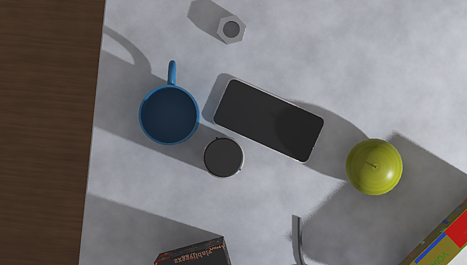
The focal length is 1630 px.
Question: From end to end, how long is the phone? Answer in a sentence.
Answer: That's around 0.15 m.

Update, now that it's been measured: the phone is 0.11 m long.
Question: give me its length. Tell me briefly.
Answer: According to the information above, 0.11 m.

